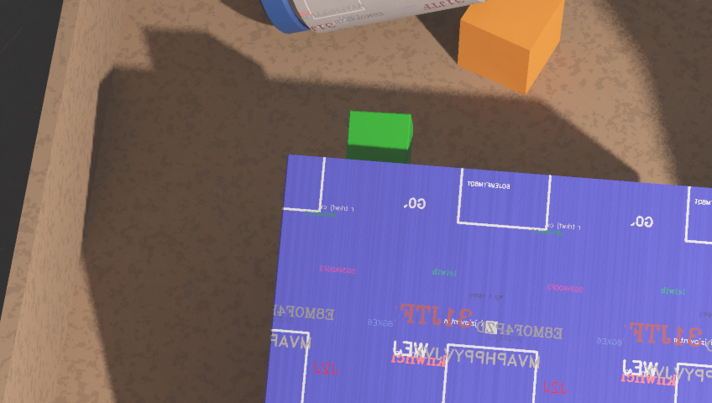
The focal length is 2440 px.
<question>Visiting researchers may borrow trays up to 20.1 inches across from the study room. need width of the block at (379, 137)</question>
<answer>I'd say 1.2 inches.</answer>
